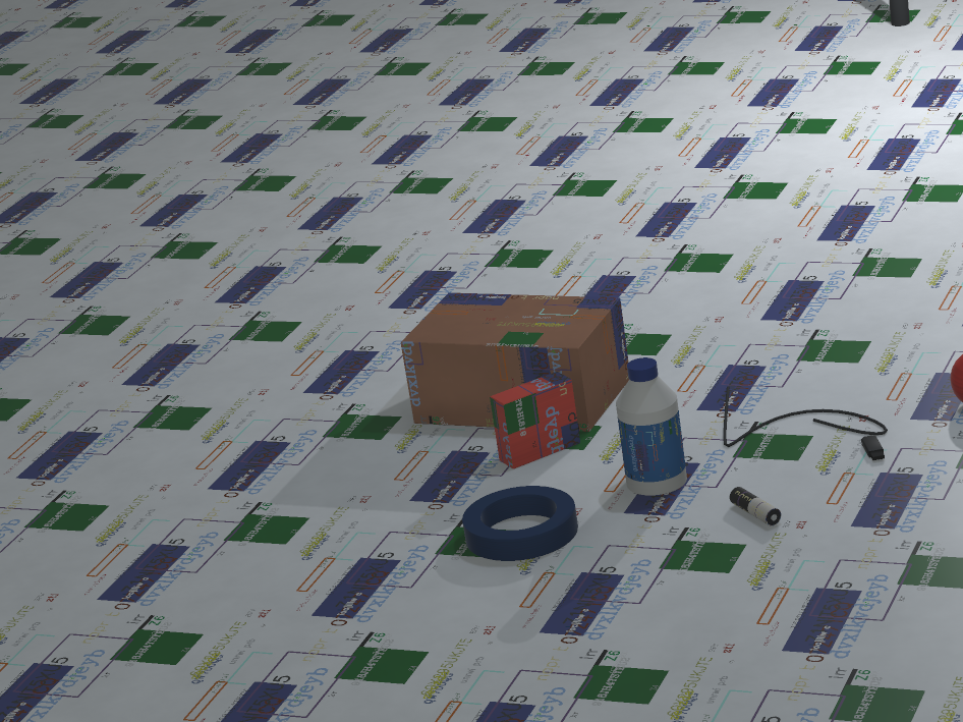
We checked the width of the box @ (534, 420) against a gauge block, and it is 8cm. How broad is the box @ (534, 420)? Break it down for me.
Actual size ≈ 8.0 cm (as stated)
So the width is 8.0 cm.
